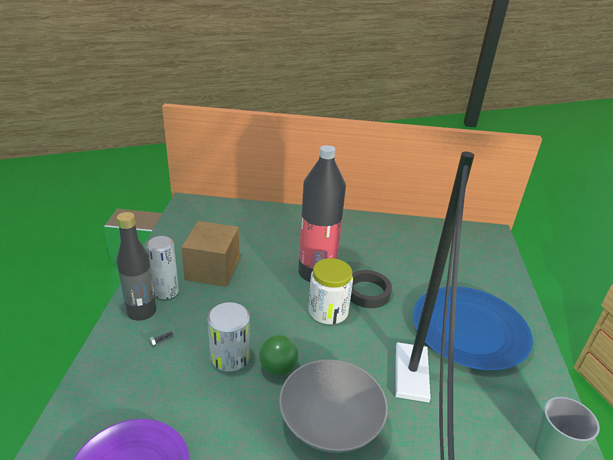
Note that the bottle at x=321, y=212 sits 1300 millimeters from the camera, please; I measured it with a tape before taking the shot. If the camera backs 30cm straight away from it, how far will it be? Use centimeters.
160cm
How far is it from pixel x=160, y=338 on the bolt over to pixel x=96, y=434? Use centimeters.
approximately 27.4cm
